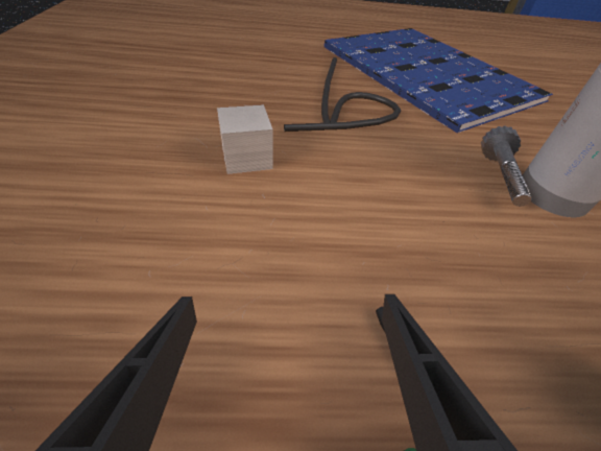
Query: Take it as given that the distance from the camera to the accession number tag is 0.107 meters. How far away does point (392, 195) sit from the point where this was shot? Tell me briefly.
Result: Approximately 0.241 meters.
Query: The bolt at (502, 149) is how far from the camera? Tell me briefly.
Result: Maybe 0.258 meters.
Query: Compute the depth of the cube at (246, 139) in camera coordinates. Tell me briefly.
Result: I'd estimate 0.23 meters.
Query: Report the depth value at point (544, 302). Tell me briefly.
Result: Depth: 0.186 meters.
